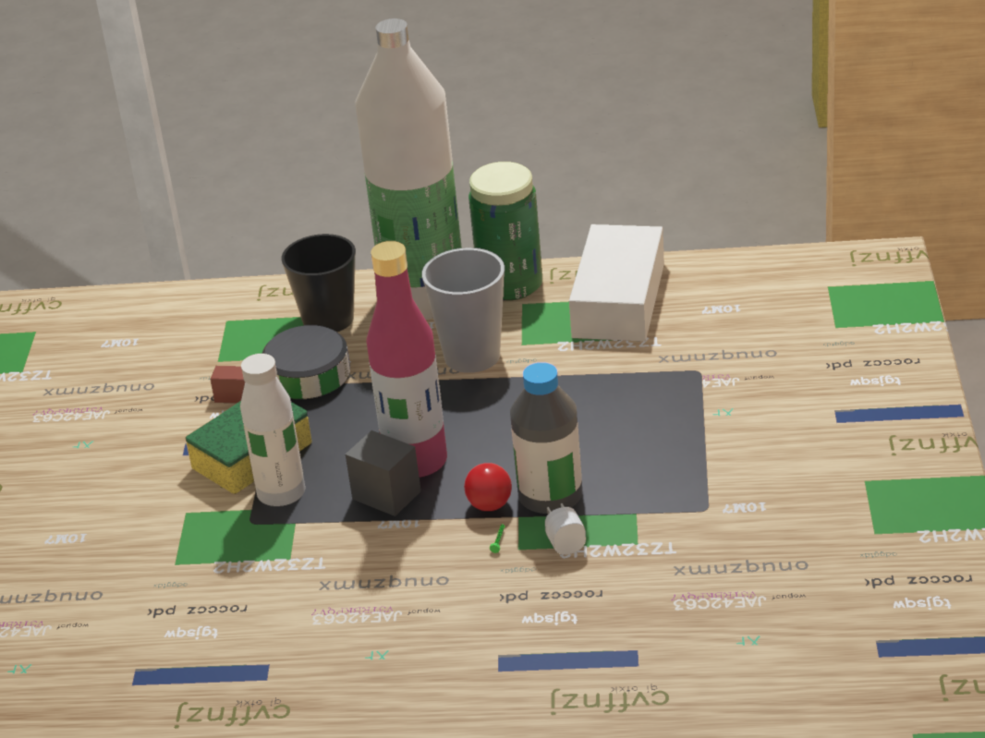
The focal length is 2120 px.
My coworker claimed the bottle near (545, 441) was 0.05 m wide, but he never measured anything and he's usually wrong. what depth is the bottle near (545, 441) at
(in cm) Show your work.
Physical size: about 5.6 cm
Edge pixels: (513, 440), (577, 434)
Apparent size = sqrt((577 - 513)^2 + (440 - 434)^2) = 64 px
Depth = focal length * physical size / apparent size = 2120 * 5.6 / 64 = 185.5 cm
